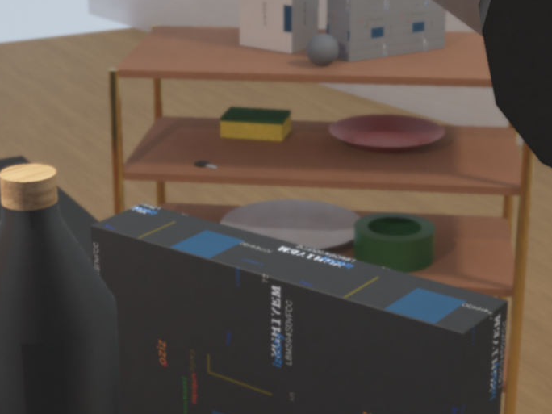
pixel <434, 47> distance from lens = 1786 millimetres.
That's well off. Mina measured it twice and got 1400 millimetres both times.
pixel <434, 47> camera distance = 1400 millimetres.
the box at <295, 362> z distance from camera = 665 millimetres.
